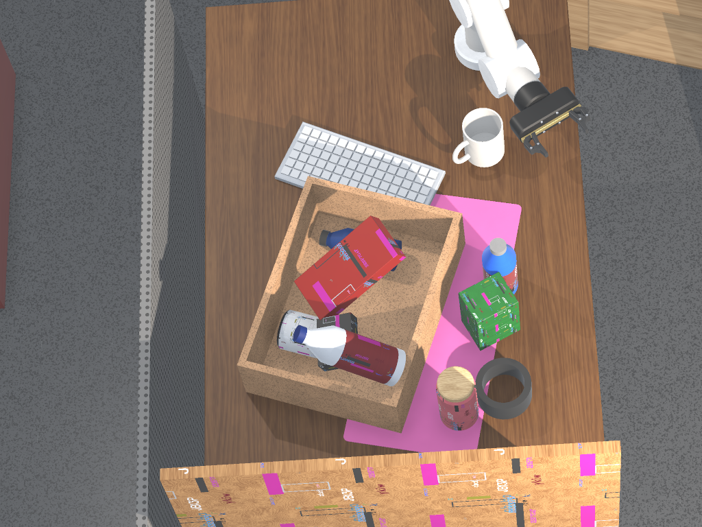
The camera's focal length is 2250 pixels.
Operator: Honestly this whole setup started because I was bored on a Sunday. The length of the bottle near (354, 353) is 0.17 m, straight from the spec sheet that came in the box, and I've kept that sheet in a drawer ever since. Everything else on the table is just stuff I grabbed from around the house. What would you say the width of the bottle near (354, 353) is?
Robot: 0.06 m
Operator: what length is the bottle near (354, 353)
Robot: 0.17 m
